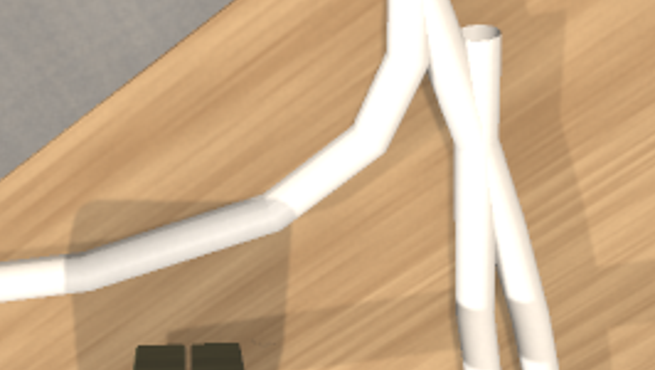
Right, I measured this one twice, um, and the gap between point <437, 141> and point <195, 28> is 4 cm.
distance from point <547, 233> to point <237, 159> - 5 cm
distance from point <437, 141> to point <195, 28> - 4 cm
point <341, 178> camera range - 12 cm
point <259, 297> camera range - 13 cm
